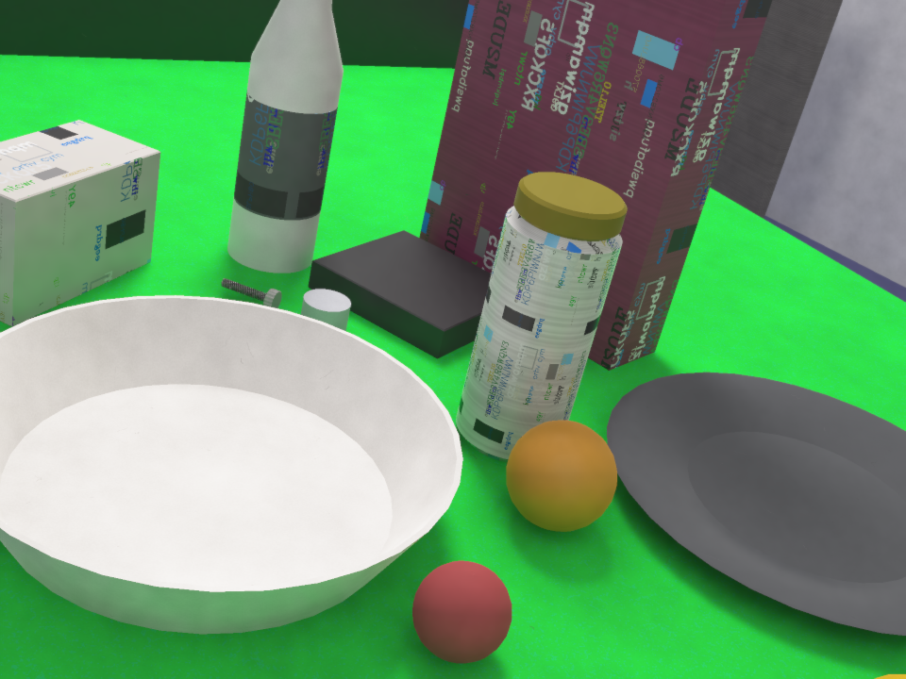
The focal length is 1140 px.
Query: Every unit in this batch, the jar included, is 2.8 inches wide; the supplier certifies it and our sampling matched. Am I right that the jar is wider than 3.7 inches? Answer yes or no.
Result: No
